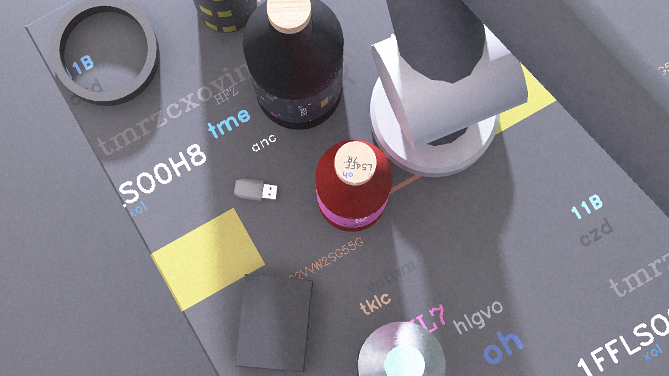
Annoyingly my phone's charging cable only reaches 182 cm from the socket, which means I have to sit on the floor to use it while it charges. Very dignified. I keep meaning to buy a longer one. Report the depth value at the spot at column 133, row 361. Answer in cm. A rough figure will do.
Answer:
208 cm.
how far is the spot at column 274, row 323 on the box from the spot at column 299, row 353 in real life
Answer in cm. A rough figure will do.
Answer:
3 cm.
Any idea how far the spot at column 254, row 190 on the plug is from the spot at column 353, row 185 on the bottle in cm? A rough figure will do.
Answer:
22 cm.
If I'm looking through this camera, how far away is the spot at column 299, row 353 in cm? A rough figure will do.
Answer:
129 cm.
